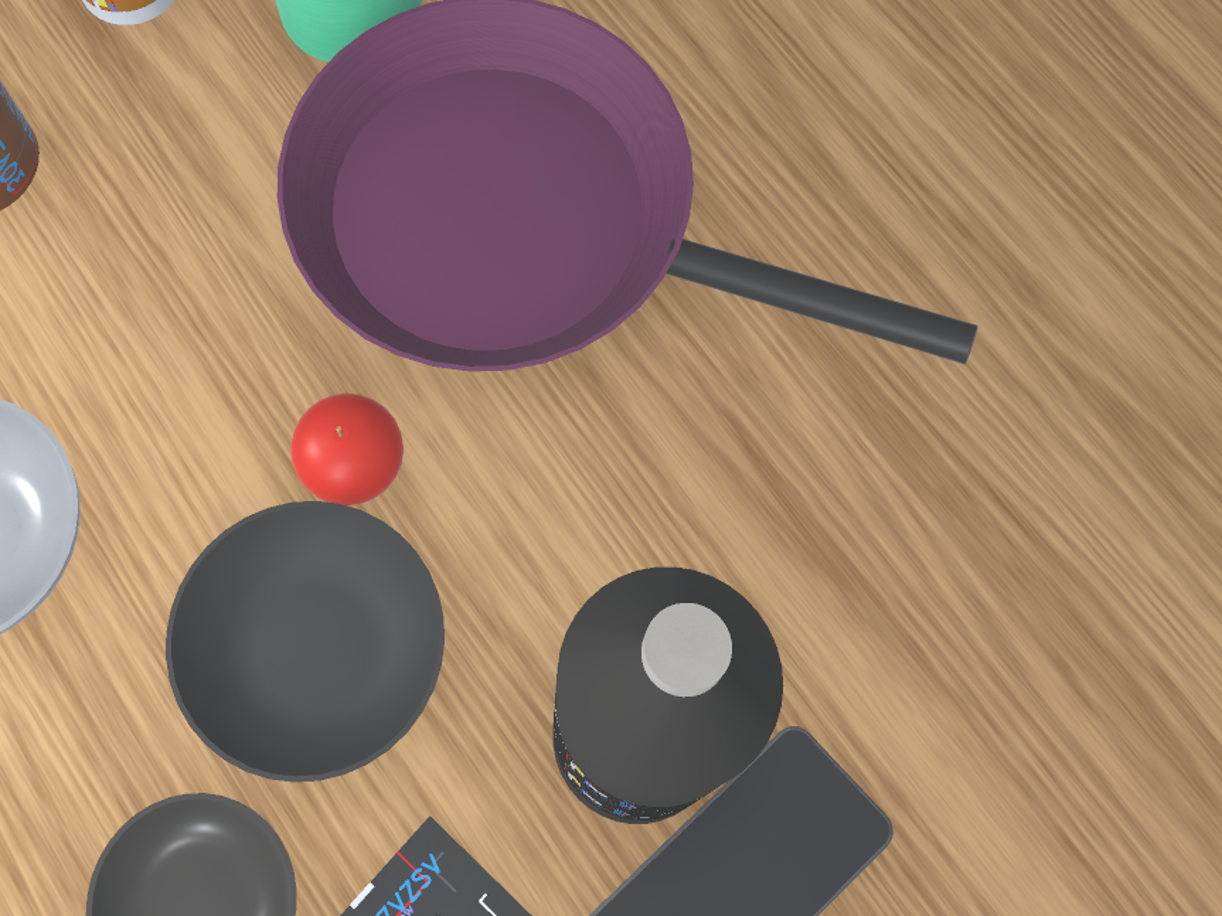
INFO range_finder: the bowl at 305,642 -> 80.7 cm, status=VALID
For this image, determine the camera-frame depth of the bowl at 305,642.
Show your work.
Distance from the camera = 80.7 cm (your figure)
There's nothing to calculate: the depth is 80.7 cm.
